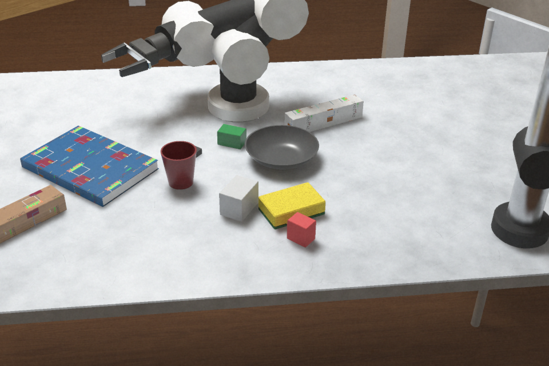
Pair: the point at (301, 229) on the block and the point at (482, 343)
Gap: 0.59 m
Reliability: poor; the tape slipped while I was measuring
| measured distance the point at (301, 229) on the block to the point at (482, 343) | 1.25 m |
